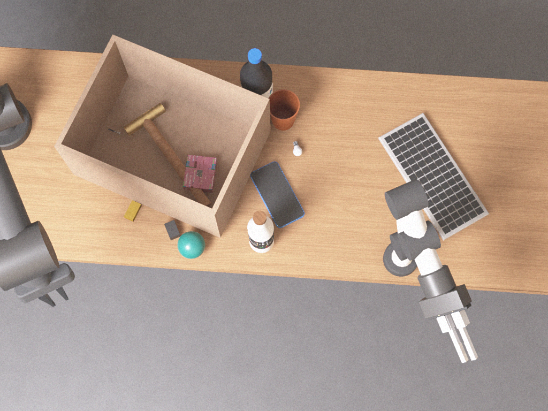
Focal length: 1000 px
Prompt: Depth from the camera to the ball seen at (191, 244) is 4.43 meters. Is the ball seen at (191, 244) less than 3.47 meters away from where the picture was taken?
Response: no

